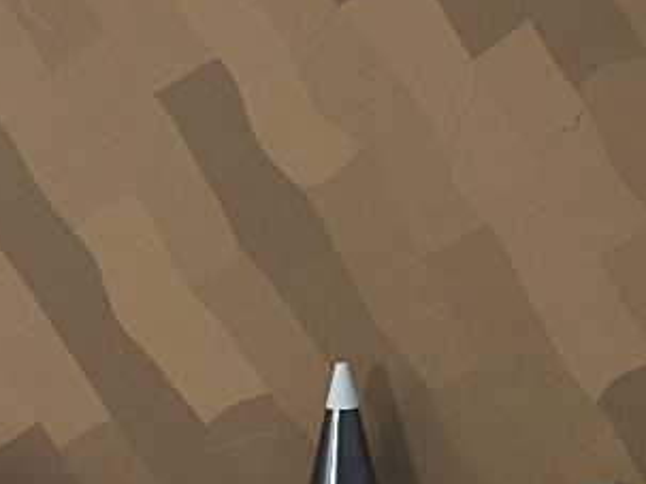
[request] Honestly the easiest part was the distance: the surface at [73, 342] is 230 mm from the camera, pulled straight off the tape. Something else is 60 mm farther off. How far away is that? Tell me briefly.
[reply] It works out to 290 mm.
